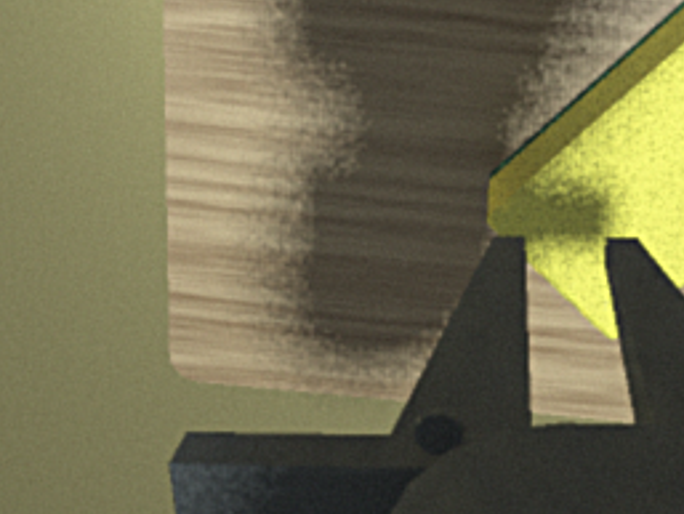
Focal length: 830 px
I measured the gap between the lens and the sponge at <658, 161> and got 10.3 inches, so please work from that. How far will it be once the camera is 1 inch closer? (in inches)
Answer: That would be 9.3 inches.
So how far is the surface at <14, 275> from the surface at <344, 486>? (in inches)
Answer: I get 12.3 inches.
